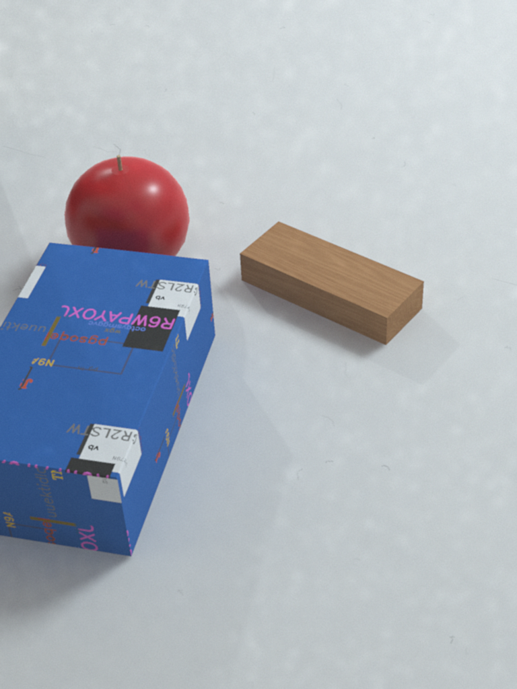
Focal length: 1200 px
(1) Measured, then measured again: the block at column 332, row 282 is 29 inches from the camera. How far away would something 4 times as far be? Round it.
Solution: 116 inches
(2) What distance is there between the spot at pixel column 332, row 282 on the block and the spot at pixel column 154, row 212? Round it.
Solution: around 5 inches
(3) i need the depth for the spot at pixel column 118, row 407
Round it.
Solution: around 24 inches
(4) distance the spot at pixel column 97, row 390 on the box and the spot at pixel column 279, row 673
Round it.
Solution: around 7 inches
